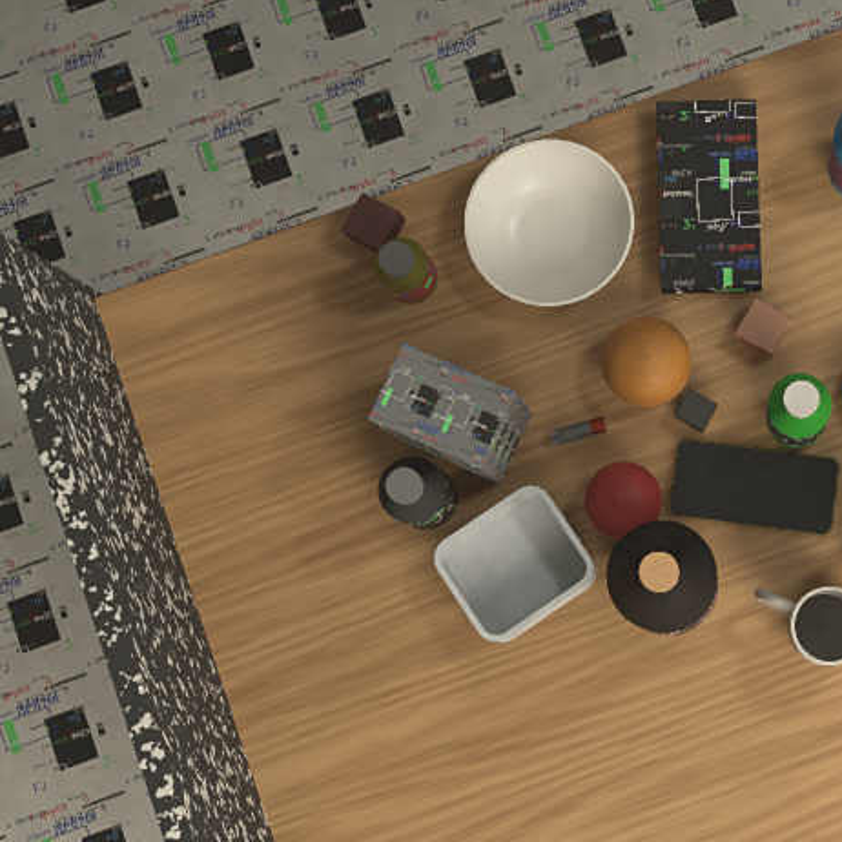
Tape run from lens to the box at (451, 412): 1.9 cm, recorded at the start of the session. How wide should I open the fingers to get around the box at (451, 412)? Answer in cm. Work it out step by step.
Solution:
1.9 cm can't be right, so I'll go by the picture.
Distance from the camera ~ 187.1 cm
Edge pixels: (433, 452), (468, 372)
Size in the image = sqrt((468 - 433)**2 + (452 - 372)**2) = 87 px
Focal length ~ 2260 px
Real size = distance from the camera * size in the image / focal length = 187.1 * 87 / 2260 = 7.2 cm
